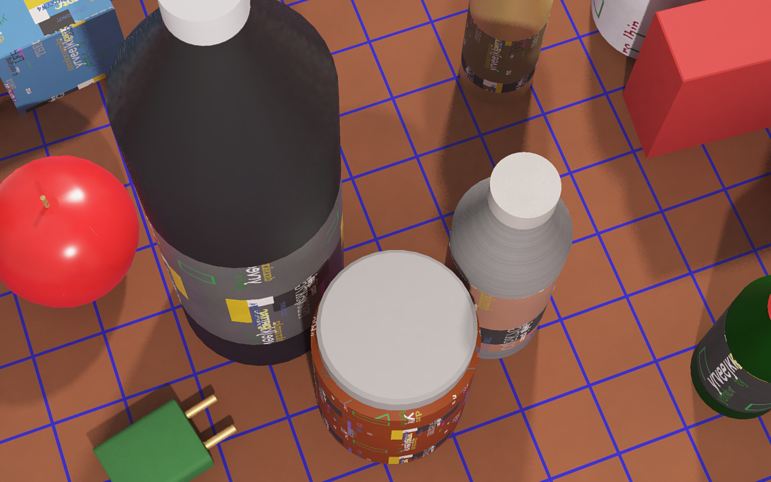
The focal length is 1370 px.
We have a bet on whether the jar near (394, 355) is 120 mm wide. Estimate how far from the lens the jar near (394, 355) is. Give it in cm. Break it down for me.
True span ≈ 7.5 cm
Edge pixels: (312, 356), (479, 356)
Span in pixels = 479 - 312 = 167 px
Depth = focal length * true span / span in pixels = 1370 * 7.5 / 167 = 61.5 cm
